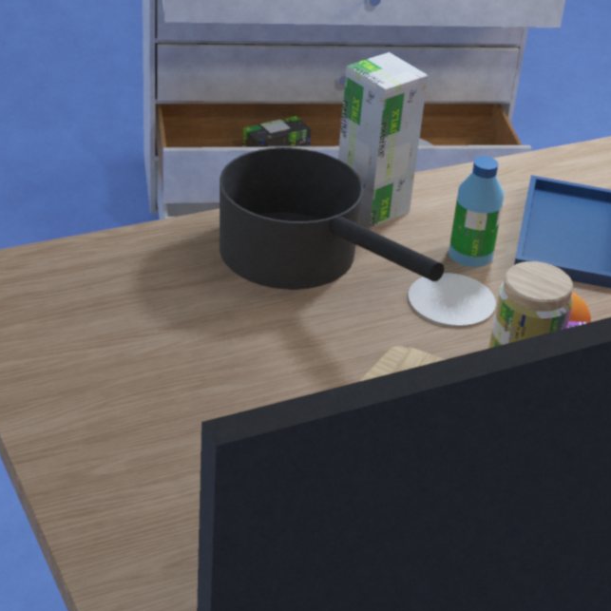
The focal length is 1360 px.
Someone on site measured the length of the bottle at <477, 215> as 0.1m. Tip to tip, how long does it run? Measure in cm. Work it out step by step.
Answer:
Real span = 10.0 cm (given)
Answer: 10.0 cm
